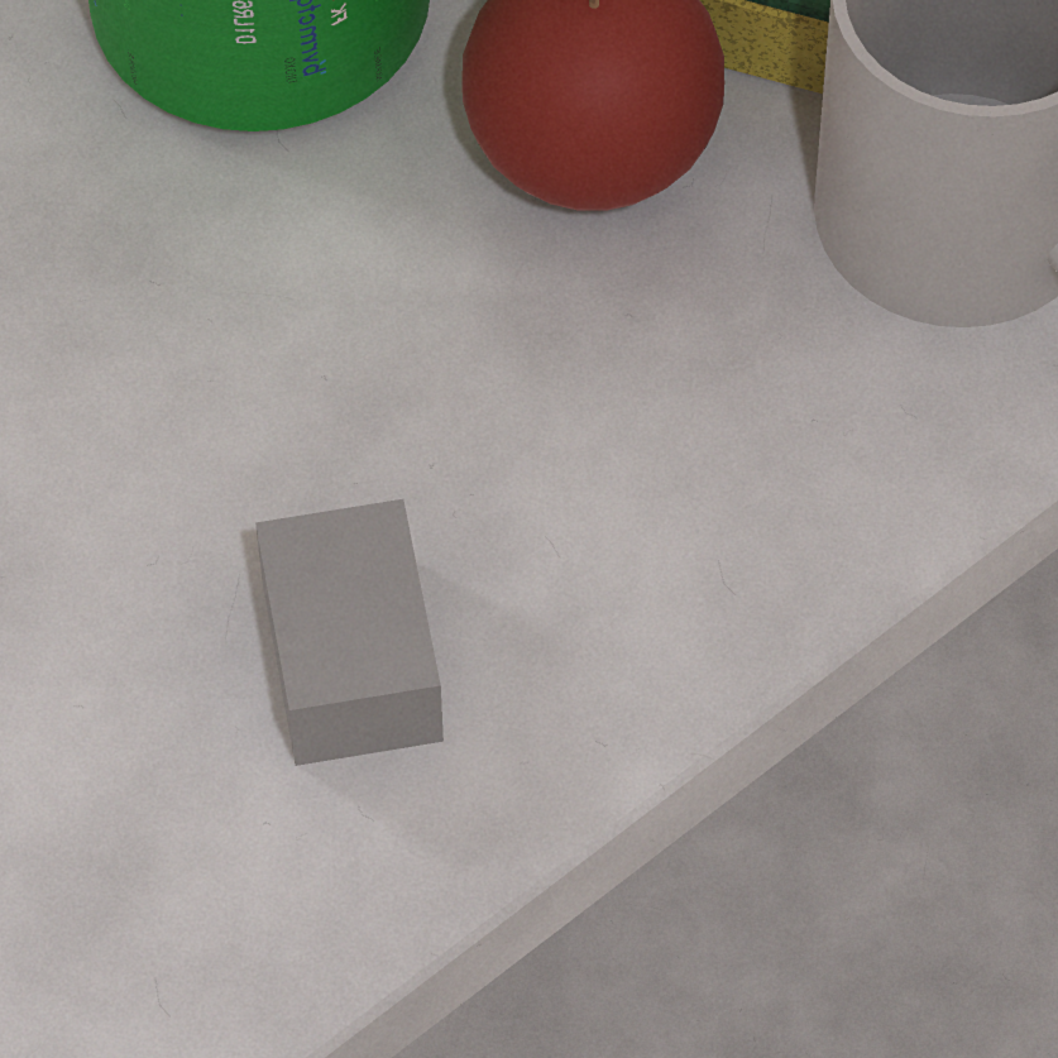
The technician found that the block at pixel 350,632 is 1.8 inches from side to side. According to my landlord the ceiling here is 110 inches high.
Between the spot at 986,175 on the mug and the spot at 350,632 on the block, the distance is 9.3 inches.
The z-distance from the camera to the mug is 53.7 inches.
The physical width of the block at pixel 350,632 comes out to 1.8 inches.
